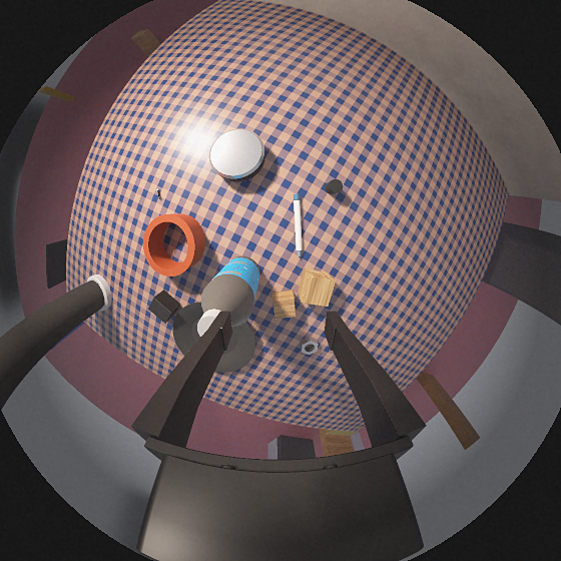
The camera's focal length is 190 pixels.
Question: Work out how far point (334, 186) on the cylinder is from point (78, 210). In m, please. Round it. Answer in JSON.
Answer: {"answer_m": 0.58}

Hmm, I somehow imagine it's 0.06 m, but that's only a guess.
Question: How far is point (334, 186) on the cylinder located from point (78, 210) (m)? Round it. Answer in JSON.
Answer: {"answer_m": 0.58}

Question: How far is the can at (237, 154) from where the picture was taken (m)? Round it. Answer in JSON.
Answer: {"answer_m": 0.23}

